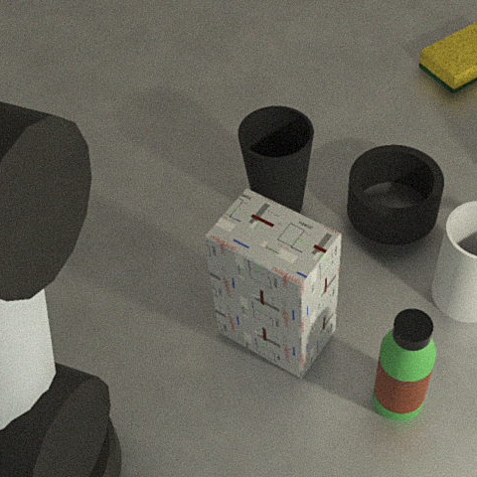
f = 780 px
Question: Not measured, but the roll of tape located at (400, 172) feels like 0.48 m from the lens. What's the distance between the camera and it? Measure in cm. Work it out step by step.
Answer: Real size ≈ 9.1 cm
Endpoints: (347, 192), (441, 198)
Size in the image = √((441 - 347)² + (198 - 192)²) = 94 px
Distance from the camera = focal length · real size / size in the image = 780 · 9.1 / 94 = 75.5 cm
